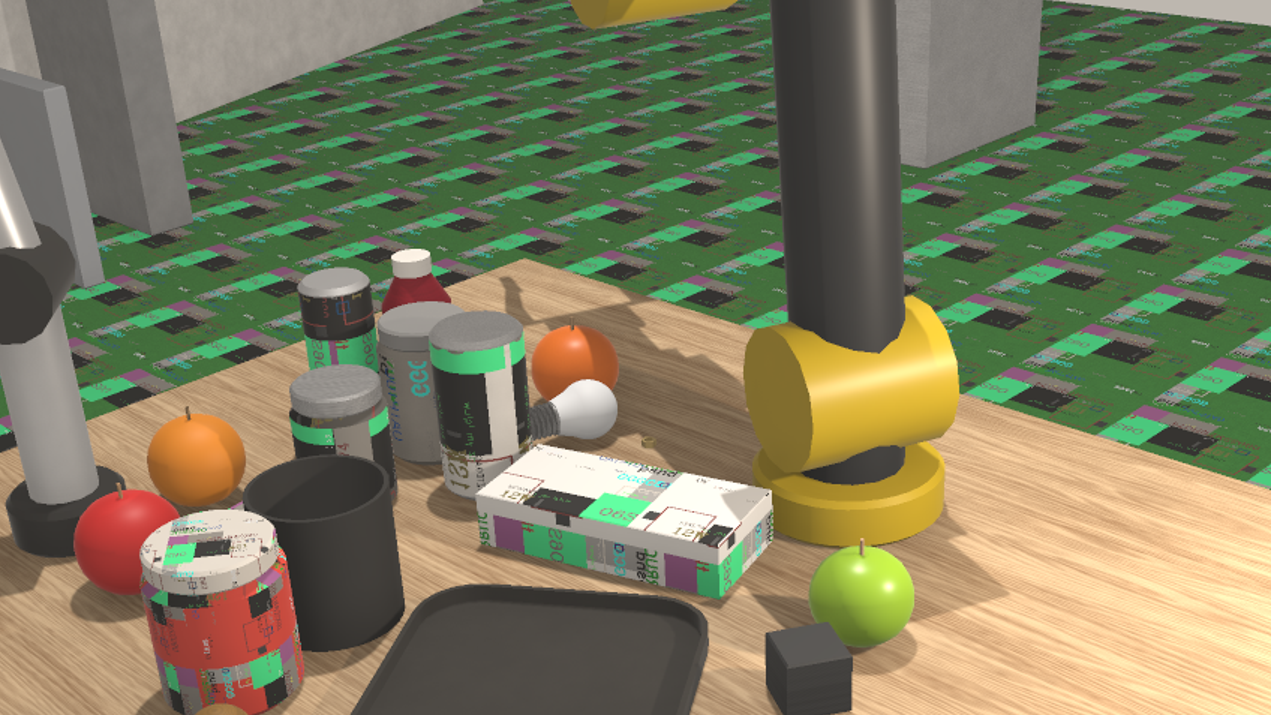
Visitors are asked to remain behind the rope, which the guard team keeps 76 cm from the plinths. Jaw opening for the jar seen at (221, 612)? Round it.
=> about 8 cm
